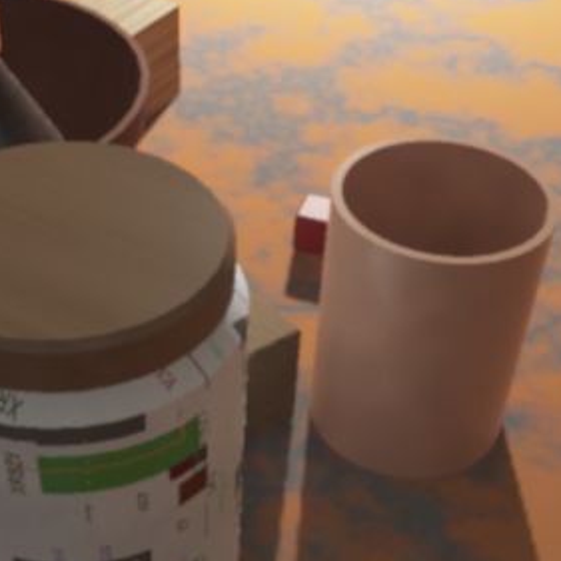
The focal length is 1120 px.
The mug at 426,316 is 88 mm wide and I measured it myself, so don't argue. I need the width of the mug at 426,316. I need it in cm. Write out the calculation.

True size = 8.8 cm (your figure)
There's nothing to calculate: the width is 8.8 cm.
